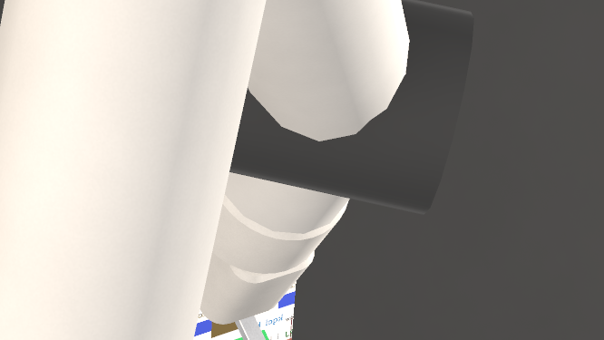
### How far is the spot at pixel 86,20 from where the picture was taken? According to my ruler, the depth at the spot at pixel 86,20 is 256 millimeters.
256 millimeters

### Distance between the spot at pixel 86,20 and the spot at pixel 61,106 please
~17 millimeters

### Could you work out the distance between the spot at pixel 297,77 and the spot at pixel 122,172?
~130 millimeters

